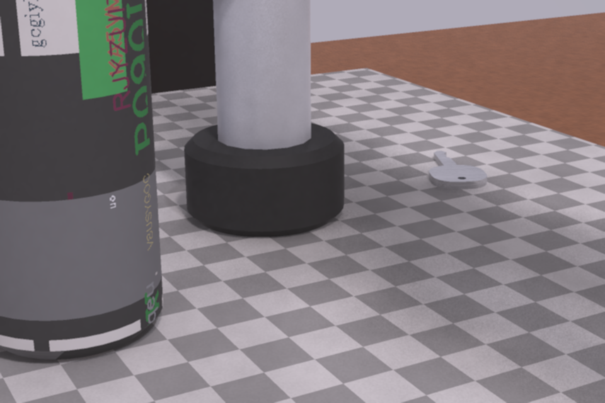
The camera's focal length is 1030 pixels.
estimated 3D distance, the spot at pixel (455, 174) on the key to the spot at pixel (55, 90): 24.9 cm.
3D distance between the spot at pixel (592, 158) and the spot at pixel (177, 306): 26.4 cm.
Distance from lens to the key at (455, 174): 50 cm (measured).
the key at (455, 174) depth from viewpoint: 50 cm.
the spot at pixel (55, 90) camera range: 29.7 cm.
